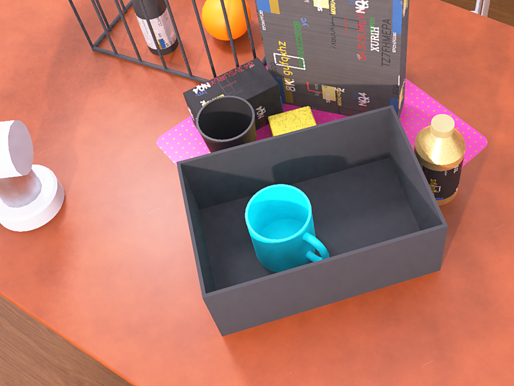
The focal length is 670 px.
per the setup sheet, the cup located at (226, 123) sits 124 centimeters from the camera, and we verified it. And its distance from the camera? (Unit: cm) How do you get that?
Depth = 124.0 cm, as given
Answer: 124.0 cm
